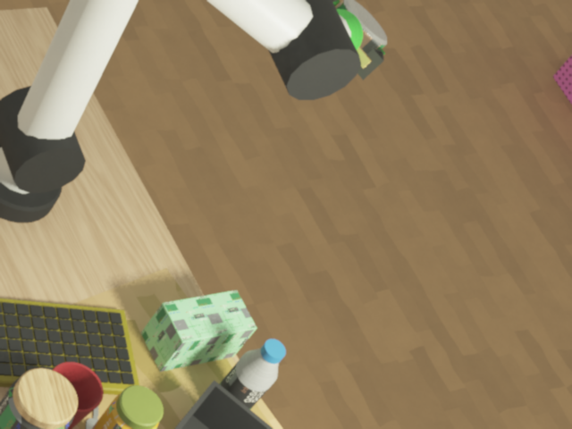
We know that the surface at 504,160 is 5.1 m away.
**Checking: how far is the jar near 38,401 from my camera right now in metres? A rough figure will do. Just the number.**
2.4

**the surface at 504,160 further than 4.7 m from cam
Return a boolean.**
true

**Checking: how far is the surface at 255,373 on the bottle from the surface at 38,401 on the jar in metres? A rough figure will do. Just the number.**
0.4

